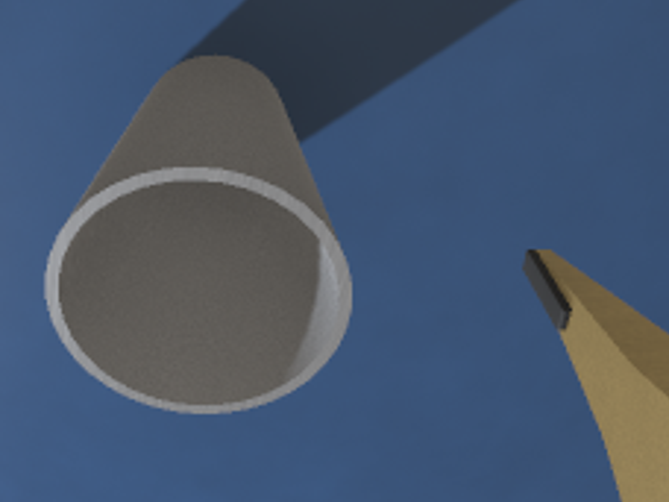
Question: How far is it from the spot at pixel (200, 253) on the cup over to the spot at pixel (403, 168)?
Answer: Going straight from the spot at pixel (200, 253) on the cup to the spot at pixel (403, 168) covers 84 mm.

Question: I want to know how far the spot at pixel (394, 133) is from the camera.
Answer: The depth at the spot at pixel (394, 133) is 265 mm.

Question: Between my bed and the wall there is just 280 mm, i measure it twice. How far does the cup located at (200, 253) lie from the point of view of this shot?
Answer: The depth at the cup located at (200, 253) is 231 mm.

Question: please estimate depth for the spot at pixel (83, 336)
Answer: The distance from the camera to the spot at pixel (83, 336) is 175 mm.

